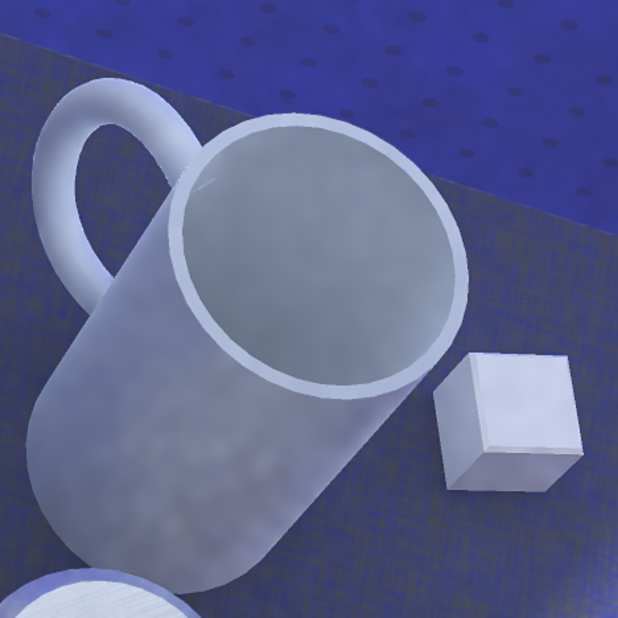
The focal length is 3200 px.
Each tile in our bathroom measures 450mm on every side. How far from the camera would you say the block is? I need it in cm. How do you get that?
Real size ≈ 3.5 cm
Opposite edges: (437, 422), (577, 422)
Size in pixels = 577 - 437 = 140 px
Distance from the camera = focal length * real size / size in pixels = 3200 * 3.5 / 140 = 80.0 cm
